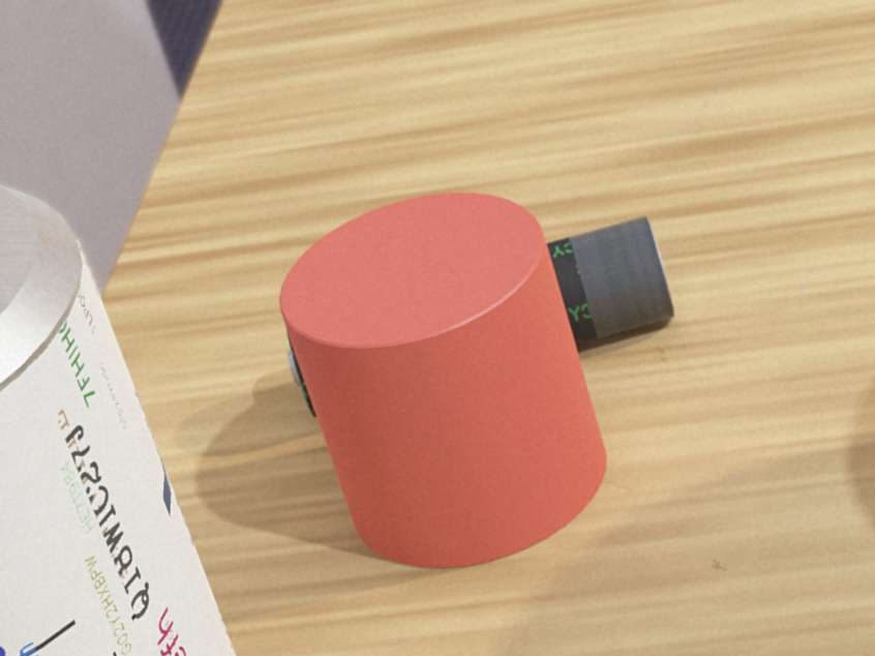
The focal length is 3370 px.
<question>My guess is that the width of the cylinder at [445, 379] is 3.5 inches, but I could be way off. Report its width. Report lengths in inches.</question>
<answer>1.7 inches</answer>
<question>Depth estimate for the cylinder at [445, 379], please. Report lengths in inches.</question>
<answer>20.4 inches</answer>
